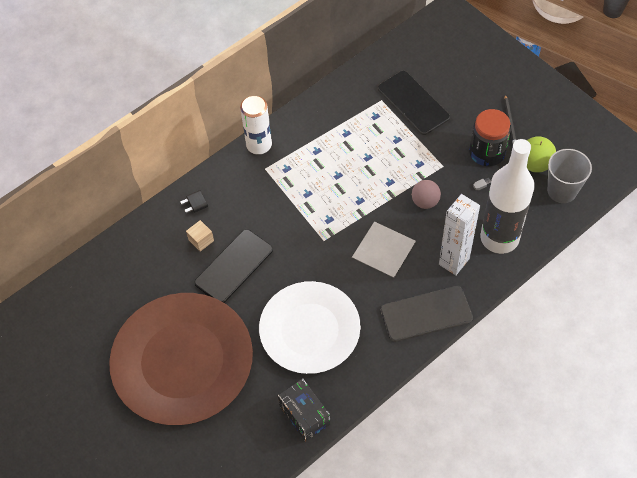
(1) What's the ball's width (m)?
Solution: 0.05 m
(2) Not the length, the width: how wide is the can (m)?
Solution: 0.05 m
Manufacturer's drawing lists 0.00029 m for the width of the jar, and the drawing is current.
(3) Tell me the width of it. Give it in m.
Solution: Roughly 0.07 m. The 0.00029 m figure must have the wrong number or unit.
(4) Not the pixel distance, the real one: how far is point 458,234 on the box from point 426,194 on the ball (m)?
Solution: 0.18 m
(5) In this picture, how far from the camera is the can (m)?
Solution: 1.99 m
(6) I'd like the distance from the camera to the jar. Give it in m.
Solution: 1.96 m
